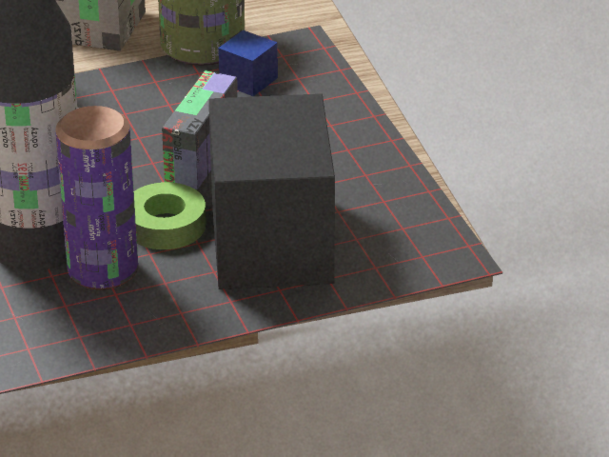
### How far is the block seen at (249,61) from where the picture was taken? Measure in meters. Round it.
1.8 m.

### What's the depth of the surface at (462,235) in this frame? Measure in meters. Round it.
1.7 m.

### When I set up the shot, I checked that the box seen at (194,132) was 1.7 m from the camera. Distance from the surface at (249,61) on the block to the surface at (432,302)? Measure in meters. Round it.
0.9 m.

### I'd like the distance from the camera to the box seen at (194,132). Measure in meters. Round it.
1.7 m.

